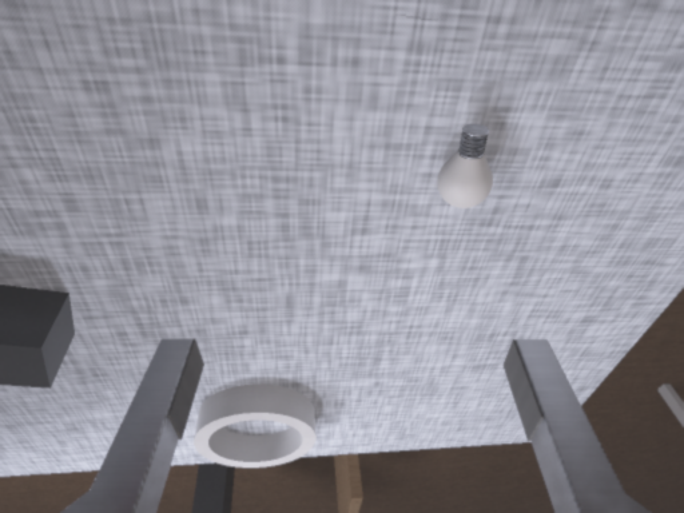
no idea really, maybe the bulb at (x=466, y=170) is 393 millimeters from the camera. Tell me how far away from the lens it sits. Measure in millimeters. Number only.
198
